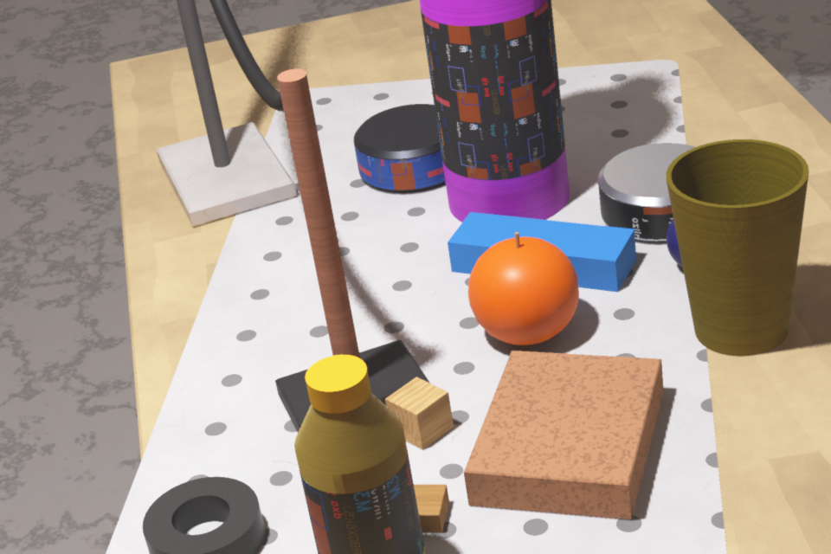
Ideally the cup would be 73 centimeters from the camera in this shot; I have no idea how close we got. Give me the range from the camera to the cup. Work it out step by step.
Physical size ≈ 6.8 cm
Endpoints: (679, 247), (798, 247)
Size in the image = 798 - 679 = 119 px
Focal length ≈ 1560 px
Depth = focal length · physical size / size in the image = 1560 · 6.8 / 119 = 89.1 cm
